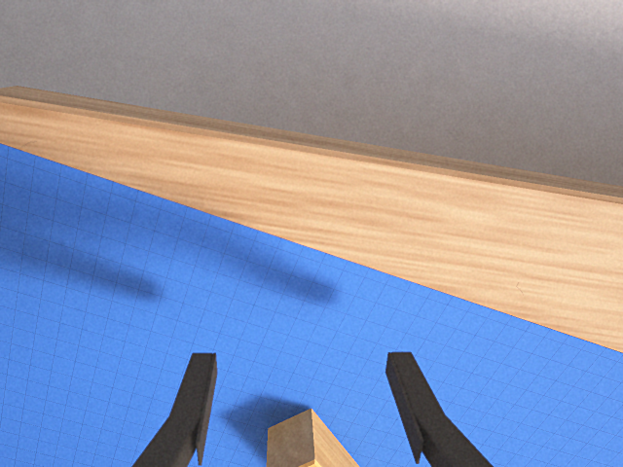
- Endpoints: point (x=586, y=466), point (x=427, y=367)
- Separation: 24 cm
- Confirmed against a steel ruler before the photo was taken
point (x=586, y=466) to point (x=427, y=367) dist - 24 cm
